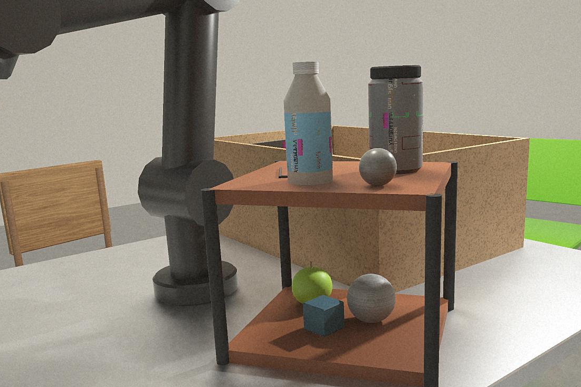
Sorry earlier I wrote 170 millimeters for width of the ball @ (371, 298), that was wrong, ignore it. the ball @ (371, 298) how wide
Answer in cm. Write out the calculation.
Distance from the camera ≈ 74.7 cm
Opposite edges: (353, 281), (388, 315)
Apparent size = √((388 - 353)² + (315 - 281)²) = 49 px
Focal length ≈ 560 px
Actual size = distance from the camera × apparent size / focal length = 74.7 × 49 / 560 = 6.5 cm
